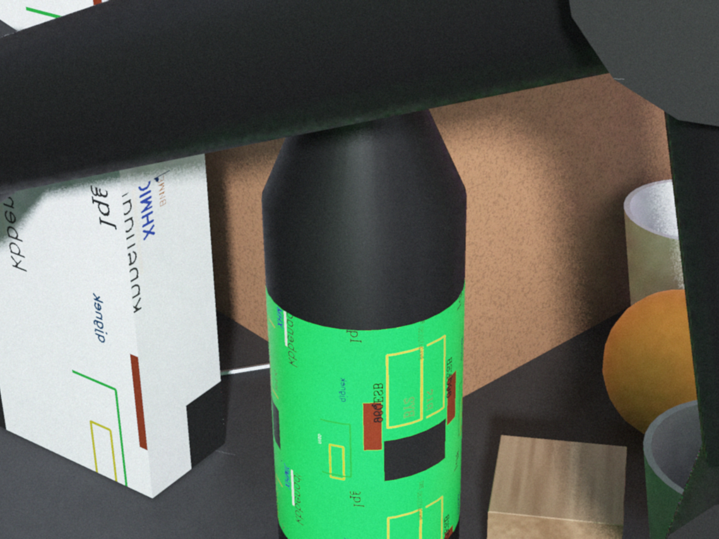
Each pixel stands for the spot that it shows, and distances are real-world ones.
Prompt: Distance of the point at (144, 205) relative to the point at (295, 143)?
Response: 12.4 centimeters

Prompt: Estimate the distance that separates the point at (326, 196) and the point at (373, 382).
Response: 7.4 centimeters

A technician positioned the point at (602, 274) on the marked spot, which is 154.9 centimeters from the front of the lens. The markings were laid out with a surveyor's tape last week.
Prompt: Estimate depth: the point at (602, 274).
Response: 154.9 centimeters

